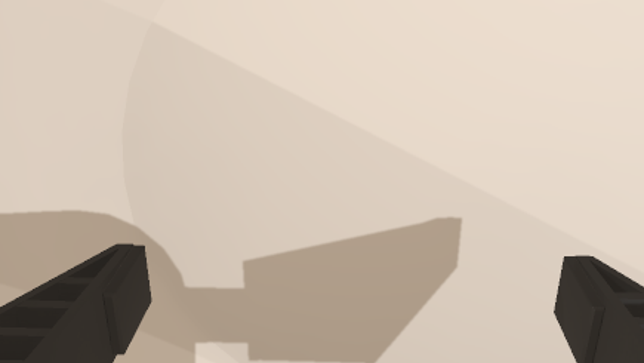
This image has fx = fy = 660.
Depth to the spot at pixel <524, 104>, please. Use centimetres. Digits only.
15.3
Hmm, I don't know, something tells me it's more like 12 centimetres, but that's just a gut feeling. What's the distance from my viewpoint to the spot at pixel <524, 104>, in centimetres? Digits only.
15.3
